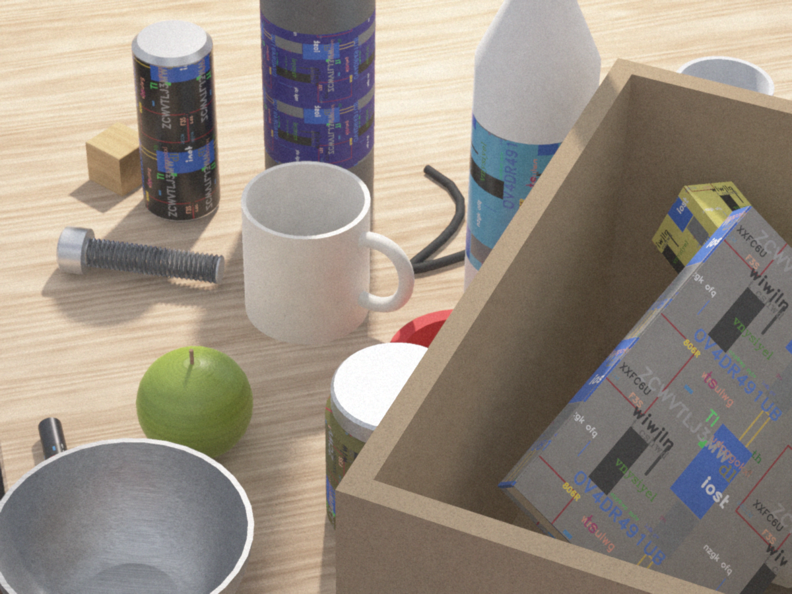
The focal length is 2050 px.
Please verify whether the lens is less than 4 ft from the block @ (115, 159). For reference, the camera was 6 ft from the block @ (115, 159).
No

